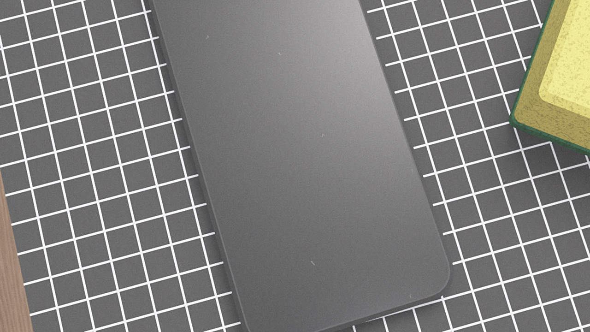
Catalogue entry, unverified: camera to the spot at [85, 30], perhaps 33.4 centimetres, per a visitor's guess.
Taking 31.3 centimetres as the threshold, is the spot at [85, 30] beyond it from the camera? no
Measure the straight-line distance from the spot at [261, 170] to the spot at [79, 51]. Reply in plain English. Roughly 7.5 centimetres in a straight line.
